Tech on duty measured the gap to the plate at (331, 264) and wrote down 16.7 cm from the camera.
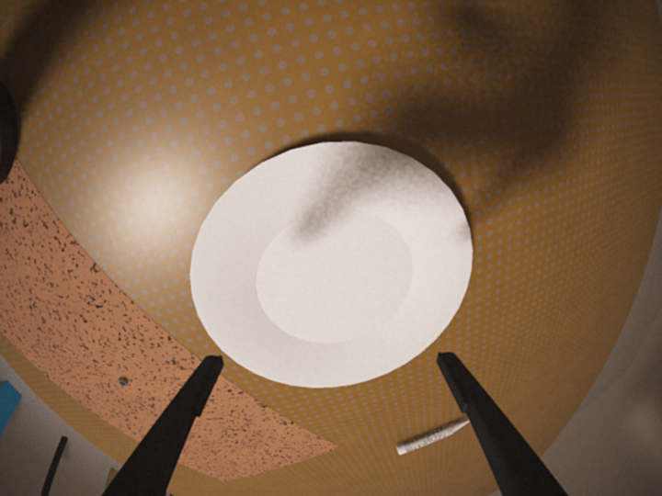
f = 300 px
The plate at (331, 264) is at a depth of 16.7 cm.
